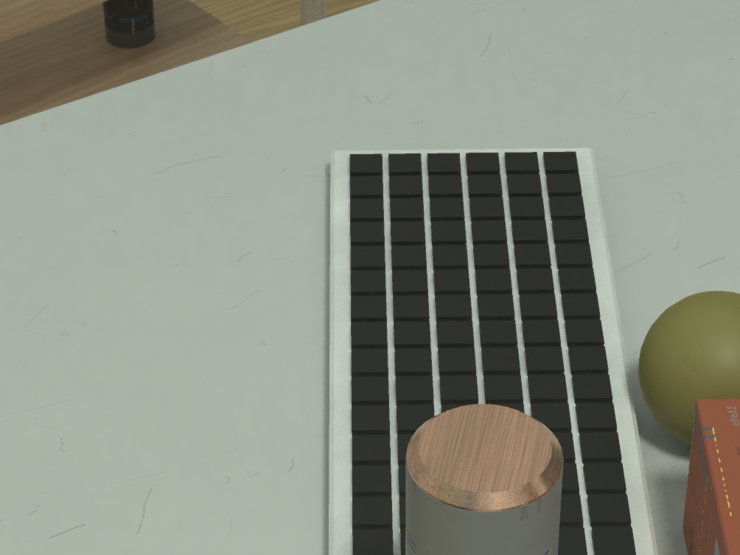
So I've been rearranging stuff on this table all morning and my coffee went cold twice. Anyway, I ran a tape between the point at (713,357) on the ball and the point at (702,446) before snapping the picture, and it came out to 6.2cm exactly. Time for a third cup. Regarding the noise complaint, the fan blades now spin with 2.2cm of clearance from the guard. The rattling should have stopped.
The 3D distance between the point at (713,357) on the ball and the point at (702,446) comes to 6.2cm.
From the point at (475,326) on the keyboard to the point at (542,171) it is 12.8cm.
